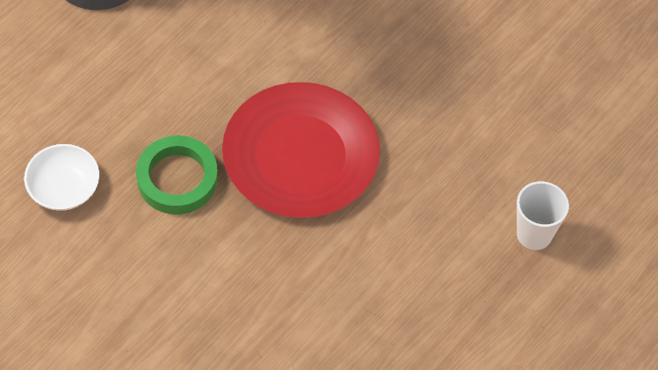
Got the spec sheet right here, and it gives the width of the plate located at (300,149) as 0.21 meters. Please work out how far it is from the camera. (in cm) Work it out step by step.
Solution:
Physical size = 21.0 cm, as given
Endpoints: (222, 149), (379, 149)
Size in pixels = 379 - 222 = 157 px
Focal length ≈ 1780 px
Depth = focal length * physical size / size in pixels = 1780 * 21.0 / 157 = 238.1 cm
